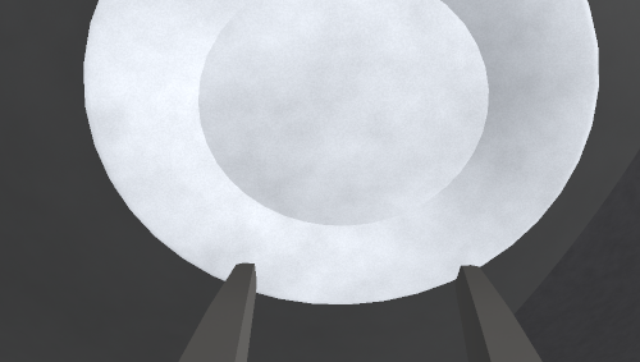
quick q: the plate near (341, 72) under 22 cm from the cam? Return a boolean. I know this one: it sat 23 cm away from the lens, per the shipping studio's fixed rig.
False
